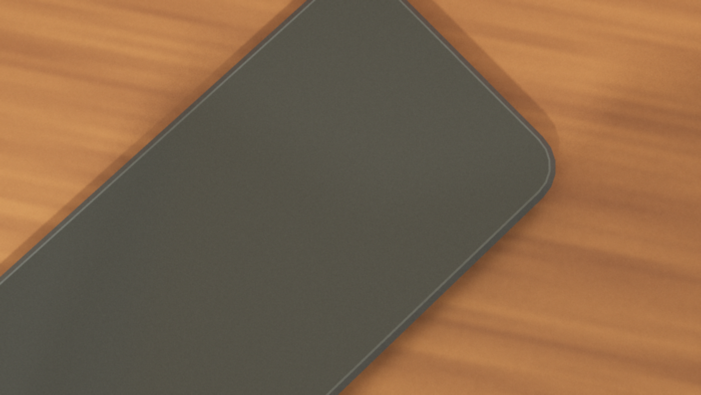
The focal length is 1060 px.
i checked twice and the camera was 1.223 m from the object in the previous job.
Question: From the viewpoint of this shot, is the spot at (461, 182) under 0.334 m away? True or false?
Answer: True

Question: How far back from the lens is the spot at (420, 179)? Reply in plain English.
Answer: Roughly 0.253 m from the viewpoint.

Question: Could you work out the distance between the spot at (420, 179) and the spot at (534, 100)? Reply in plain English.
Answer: approx 0.037 m

